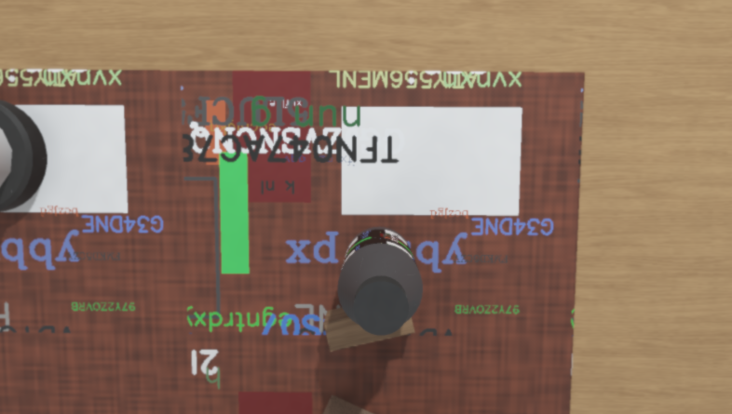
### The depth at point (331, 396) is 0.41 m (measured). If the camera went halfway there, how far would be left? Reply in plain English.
That comes to 0.205 m.

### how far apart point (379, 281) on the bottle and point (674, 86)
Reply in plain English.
I get 1.097 m.

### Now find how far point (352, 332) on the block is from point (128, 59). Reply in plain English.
0.98 m

